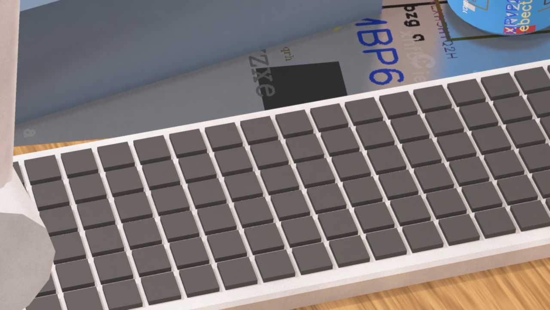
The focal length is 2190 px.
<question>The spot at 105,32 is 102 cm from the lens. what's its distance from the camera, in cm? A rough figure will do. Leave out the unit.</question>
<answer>102</answer>
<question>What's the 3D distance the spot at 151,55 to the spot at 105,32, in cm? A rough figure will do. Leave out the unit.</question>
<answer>3</answer>
